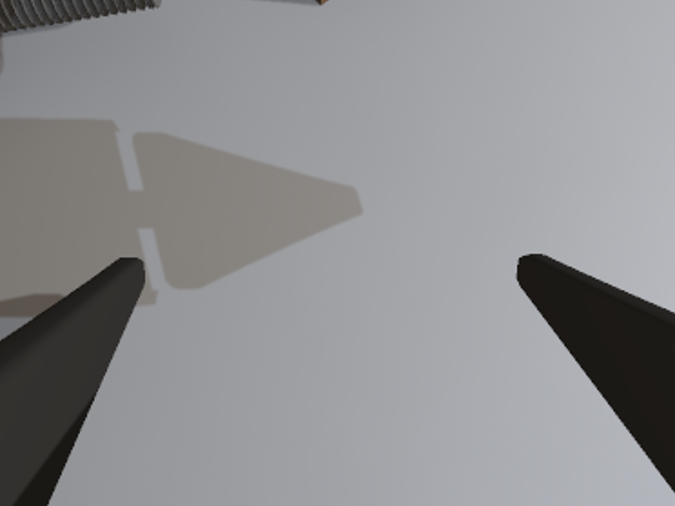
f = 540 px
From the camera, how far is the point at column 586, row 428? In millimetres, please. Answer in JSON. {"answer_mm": 180}
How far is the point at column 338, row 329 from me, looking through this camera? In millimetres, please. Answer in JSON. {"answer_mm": 179}
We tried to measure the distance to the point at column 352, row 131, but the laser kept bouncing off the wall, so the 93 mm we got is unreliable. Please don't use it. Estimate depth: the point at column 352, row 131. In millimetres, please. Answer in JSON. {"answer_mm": 189}
